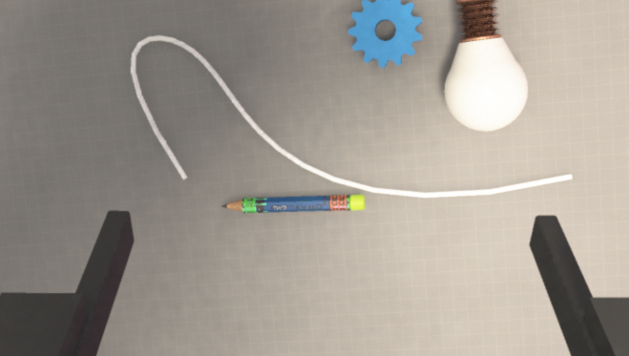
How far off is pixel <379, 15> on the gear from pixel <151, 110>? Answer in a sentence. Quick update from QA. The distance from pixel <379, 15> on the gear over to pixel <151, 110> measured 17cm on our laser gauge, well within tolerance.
I get 17cm.
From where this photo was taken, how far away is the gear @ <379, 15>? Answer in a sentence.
That's 45.9cm.
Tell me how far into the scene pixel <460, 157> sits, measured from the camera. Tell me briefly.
47.9cm.
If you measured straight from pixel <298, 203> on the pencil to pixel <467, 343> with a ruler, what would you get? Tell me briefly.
Straight line: 15.1cm.
